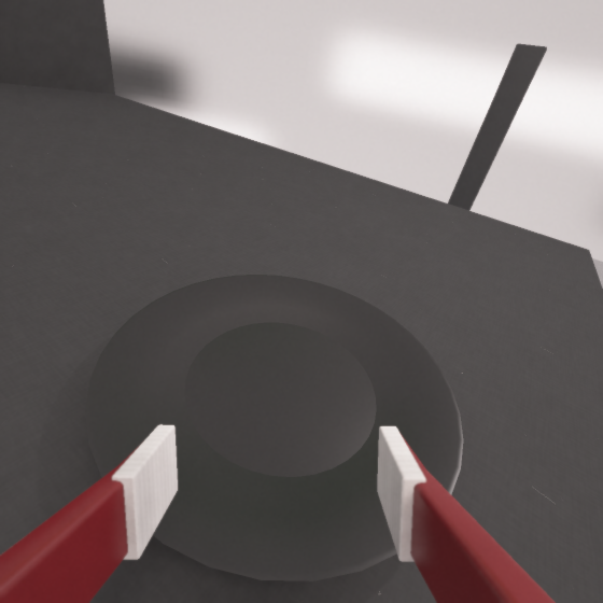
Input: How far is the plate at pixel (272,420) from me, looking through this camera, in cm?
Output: 21.7
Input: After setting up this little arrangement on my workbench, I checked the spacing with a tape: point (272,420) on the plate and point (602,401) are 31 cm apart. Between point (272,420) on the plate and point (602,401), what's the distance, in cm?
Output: 31
